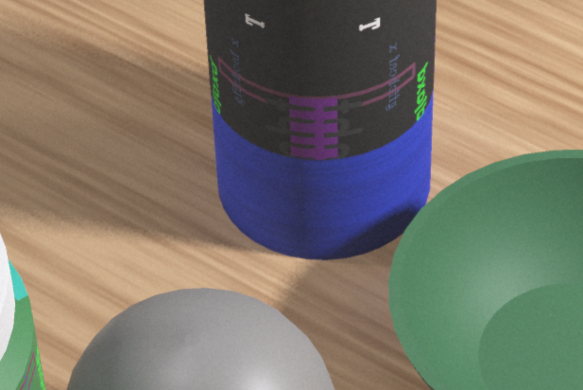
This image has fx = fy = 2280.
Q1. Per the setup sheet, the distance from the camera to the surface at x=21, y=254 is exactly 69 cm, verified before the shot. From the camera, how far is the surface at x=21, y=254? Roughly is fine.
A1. 69 cm

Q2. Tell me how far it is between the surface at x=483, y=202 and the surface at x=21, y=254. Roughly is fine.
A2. 14 cm

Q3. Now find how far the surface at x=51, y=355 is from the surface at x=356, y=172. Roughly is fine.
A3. 10 cm

